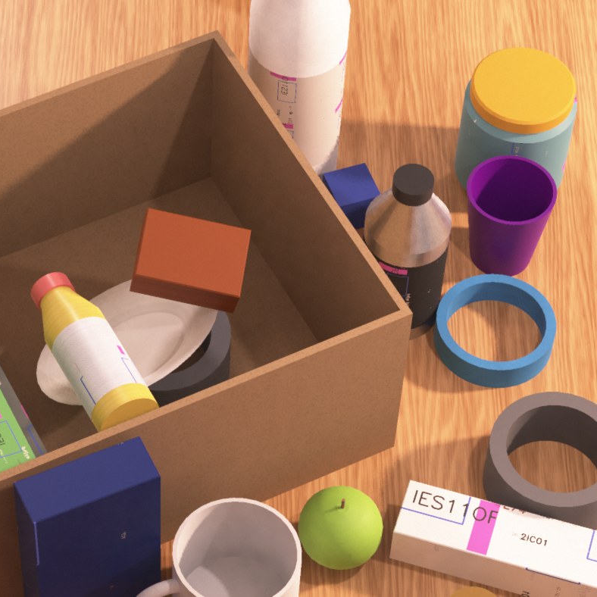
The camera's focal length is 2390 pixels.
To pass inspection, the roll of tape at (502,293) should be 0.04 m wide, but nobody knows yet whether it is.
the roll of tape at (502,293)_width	0.09 m
